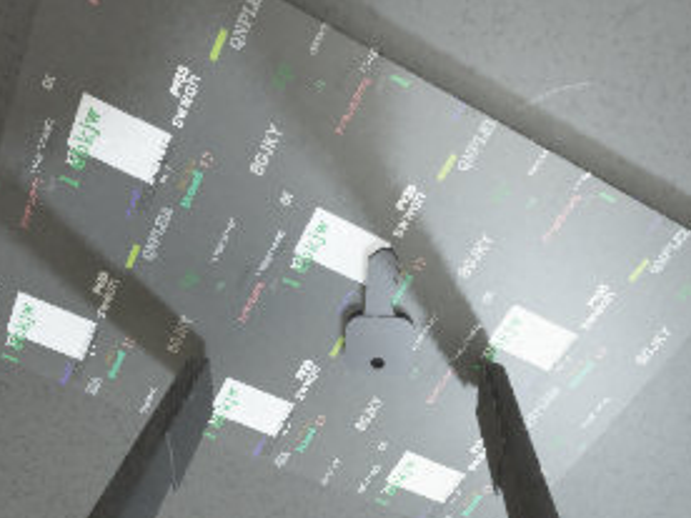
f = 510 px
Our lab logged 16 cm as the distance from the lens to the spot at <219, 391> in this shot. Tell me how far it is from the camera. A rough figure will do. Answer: 16 cm.
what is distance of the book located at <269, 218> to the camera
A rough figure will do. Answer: 13 cm.
